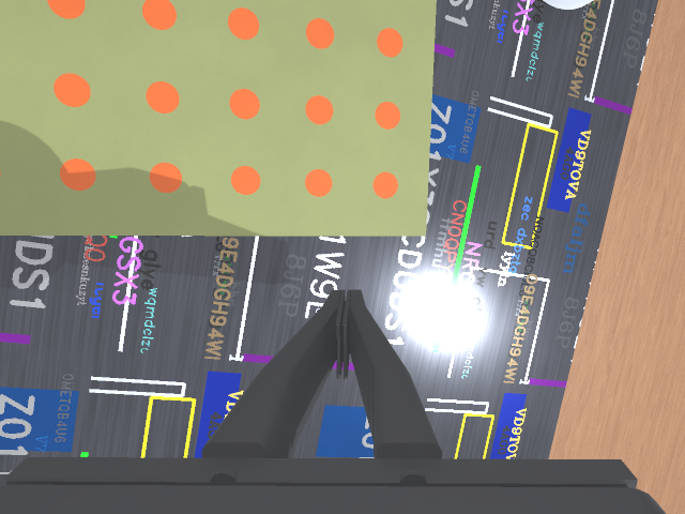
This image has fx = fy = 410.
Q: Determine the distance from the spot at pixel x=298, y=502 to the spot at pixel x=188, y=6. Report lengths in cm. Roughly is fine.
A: 21 centimetres
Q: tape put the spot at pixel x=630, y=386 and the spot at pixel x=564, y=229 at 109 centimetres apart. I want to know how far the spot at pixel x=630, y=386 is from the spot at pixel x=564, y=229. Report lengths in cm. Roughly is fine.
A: 109 centimetres
